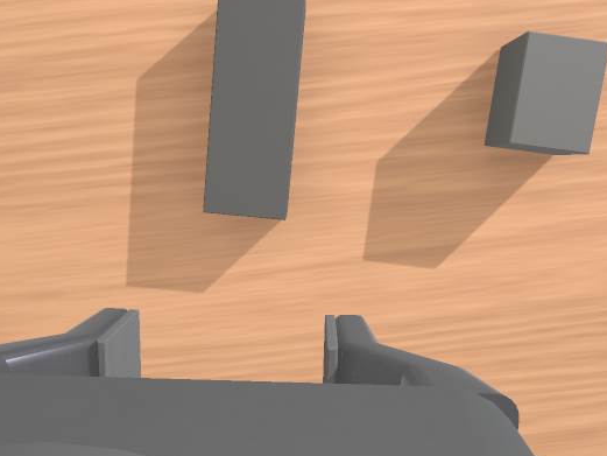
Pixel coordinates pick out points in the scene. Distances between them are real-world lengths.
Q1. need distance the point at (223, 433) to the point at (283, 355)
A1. 13 inches

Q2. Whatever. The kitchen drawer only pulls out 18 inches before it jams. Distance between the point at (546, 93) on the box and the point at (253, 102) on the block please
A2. 7 inches

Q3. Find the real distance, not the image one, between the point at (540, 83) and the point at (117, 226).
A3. 11 inches

